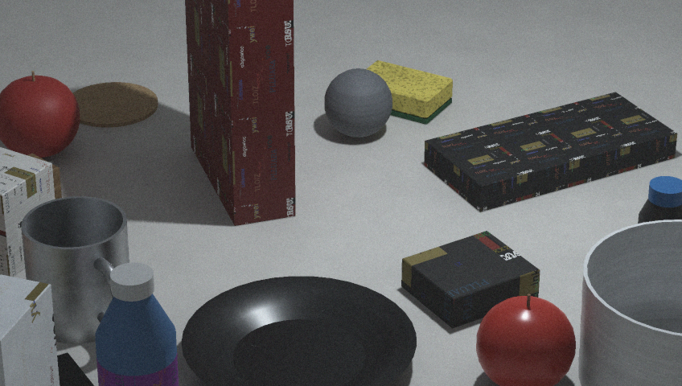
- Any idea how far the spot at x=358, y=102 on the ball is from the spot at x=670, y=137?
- ~0.3 metres
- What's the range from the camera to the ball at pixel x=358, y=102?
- ~1.76 metres
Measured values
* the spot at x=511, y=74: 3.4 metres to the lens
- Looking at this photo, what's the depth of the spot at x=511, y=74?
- 3.4 metres
